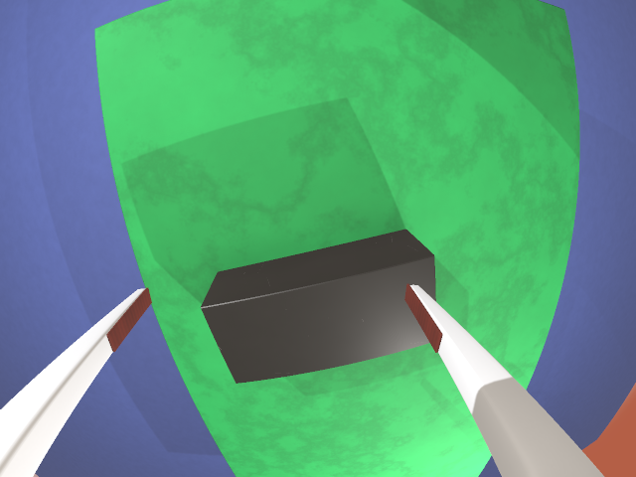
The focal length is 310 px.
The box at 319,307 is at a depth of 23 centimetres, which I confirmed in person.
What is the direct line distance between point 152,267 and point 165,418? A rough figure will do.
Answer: It comes to 180 centimetres.
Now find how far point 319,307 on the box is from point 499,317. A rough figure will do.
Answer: It comes to 26 centimetres.
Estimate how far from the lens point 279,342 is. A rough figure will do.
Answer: Depth: 24 centimetres.
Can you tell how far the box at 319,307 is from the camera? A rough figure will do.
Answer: It's 23 centimetres away.
